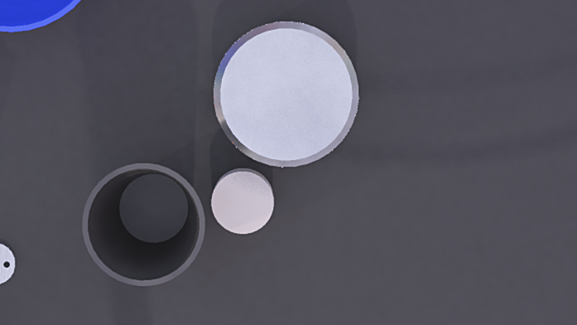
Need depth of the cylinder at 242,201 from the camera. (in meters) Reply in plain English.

Looks like 1.063 m.

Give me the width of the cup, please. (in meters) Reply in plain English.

Something like 0.067 m.

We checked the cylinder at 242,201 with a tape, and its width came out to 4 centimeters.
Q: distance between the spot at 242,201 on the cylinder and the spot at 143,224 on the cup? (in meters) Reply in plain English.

0.073 m

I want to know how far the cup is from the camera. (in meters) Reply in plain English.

The camera is 1.192 m from the cup.

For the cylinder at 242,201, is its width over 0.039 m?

yes

